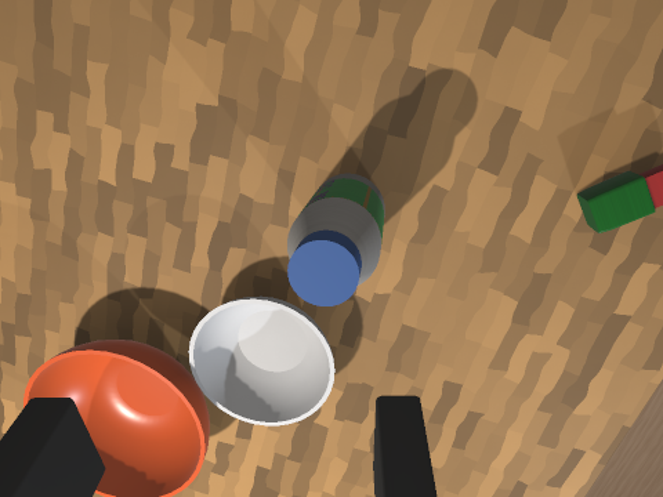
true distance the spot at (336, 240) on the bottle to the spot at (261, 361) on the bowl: 17 centimeters
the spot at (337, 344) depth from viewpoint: 32 centimeters
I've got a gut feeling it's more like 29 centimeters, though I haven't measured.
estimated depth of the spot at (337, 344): 32 centimeters
